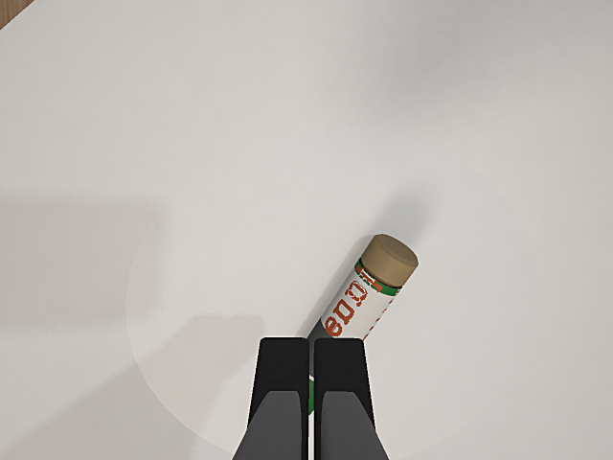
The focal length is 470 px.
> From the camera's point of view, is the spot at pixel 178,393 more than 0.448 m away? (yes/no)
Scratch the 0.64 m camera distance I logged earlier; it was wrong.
no
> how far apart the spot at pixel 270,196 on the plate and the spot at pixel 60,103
0.053 m
